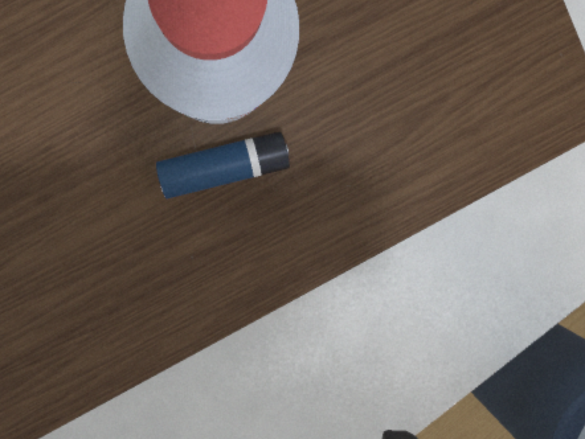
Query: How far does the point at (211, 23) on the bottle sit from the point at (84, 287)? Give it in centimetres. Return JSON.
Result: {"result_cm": 22.2}
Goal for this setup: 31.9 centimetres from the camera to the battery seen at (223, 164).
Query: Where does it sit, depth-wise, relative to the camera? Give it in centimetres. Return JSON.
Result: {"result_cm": 29.5}
